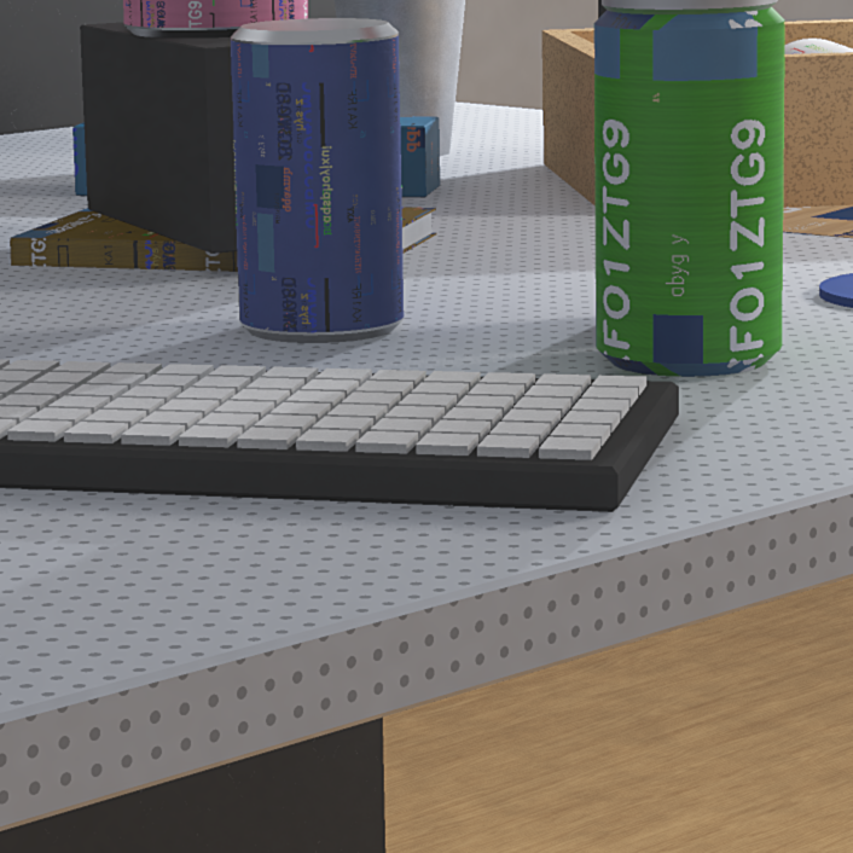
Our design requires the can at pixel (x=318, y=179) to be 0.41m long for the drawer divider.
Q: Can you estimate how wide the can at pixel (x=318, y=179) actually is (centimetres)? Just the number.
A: 6.4
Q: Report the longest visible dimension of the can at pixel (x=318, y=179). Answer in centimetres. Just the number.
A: 12.6
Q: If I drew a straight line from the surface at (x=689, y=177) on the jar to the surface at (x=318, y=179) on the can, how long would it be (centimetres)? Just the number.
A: 15.8
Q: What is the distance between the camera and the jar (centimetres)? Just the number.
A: 104.5
